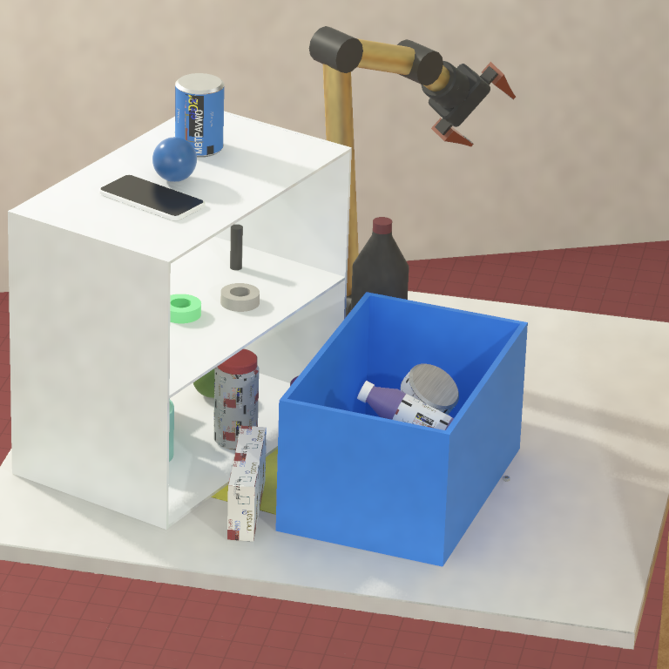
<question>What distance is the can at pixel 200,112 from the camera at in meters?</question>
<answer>5.02 m</answer>
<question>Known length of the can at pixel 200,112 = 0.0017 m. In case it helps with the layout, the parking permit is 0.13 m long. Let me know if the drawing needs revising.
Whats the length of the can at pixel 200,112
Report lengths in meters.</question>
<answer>I think there's been a mix-up: it looks like 0.13 m, not 0.0017 m.</answer>
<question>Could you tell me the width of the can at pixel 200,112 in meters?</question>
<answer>0.07 m</answer>
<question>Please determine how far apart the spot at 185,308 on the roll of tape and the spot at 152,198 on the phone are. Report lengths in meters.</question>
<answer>0.22 m</answer>
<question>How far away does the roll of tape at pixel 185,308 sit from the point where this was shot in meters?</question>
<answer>5.05 m</answer>
